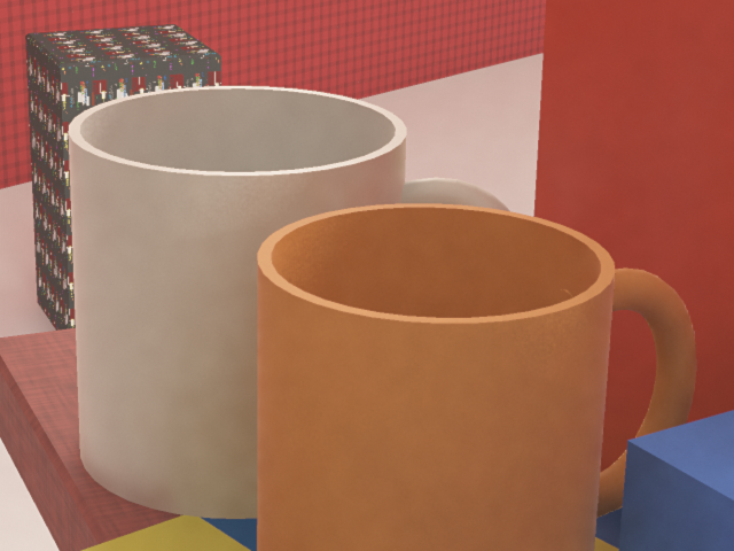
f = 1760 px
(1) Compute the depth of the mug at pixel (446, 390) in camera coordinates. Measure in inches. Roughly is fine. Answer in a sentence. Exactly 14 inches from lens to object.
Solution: The depth of the mug at pixel (446, 390) is 14 inches.
